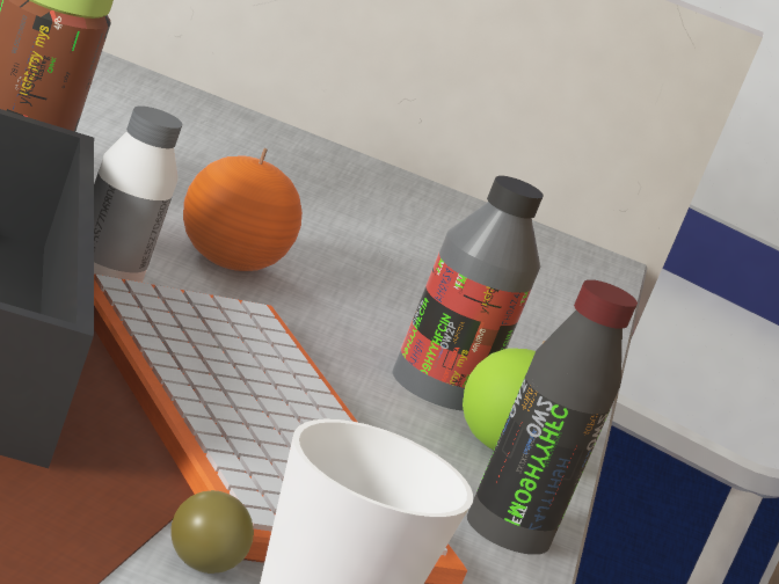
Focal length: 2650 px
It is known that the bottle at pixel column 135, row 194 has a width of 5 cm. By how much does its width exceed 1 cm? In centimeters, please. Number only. 4
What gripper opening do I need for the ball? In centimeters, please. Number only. 4.3
